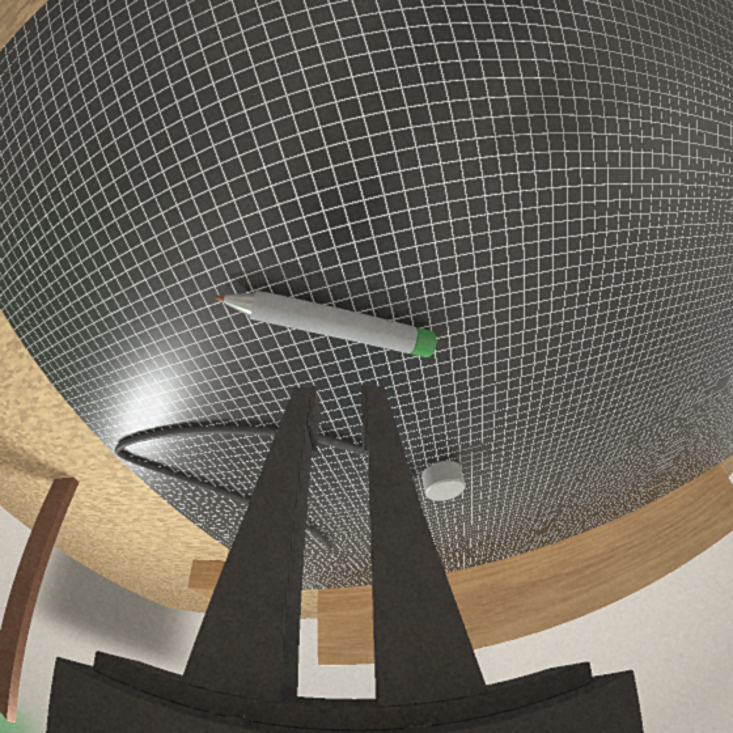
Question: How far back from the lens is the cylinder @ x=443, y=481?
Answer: Around 271 mm.

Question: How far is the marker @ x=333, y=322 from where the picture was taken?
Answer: Around 178 mm.

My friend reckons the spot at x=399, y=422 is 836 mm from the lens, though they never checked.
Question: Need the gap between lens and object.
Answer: Around 252 mm.

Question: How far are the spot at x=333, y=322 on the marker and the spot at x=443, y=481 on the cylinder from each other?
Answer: Around 172 mm.

